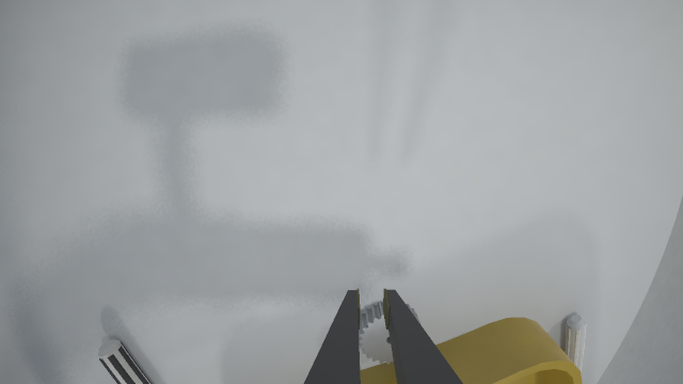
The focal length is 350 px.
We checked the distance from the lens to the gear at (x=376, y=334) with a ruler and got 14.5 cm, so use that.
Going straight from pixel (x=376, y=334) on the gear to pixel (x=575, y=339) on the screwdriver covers 11.9 cm.
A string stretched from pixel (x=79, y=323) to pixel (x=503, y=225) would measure 24.2 cm.
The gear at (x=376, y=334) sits 14.5 cm from the camera.
